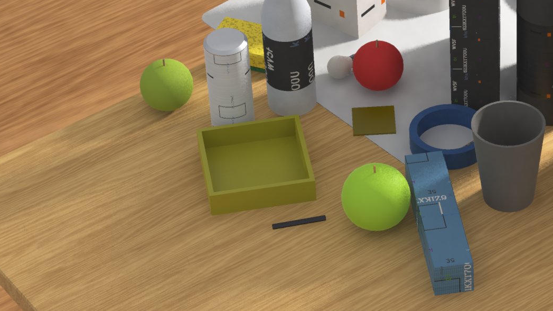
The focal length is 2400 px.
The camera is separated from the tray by 2.86 metres.
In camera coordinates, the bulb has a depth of 2.96 metres.
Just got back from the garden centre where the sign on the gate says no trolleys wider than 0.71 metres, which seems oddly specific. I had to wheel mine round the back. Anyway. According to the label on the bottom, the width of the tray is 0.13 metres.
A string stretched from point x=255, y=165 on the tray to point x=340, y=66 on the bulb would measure 0.19 metres.
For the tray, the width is 0.13 metres.
